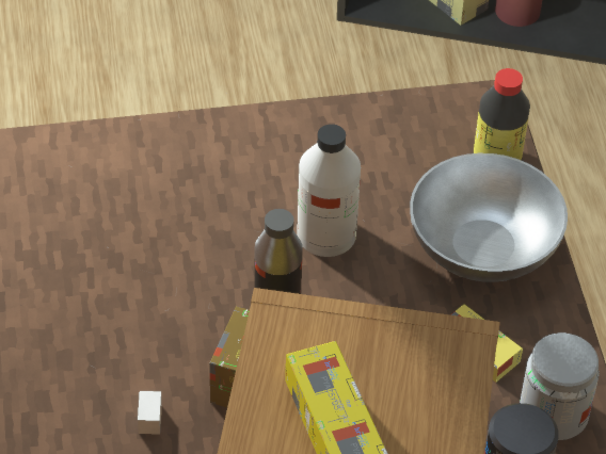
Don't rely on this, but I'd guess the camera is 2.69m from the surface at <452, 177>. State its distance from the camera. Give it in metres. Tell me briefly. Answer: 2.12m, roughly.
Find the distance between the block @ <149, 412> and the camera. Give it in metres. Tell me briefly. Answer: 1.92m from the camera.
